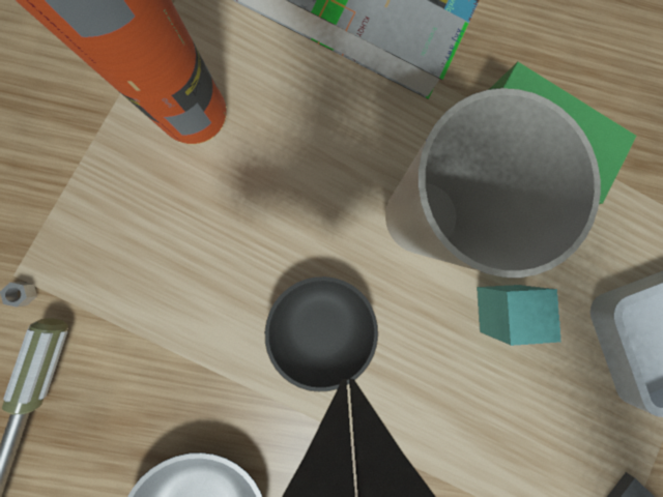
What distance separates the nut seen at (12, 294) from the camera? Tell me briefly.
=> The z-distance from the camera to the nut seen at (12, 294) is 21.1 centimeters.
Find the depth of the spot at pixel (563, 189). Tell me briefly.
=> The spot at pixel (563, 189) has a depth from the camera of 15 centimeters.
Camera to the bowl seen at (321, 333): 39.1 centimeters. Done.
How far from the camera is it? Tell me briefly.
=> The range from the camera to the bowl seen at (321, 333) is 39.1 centimeters.
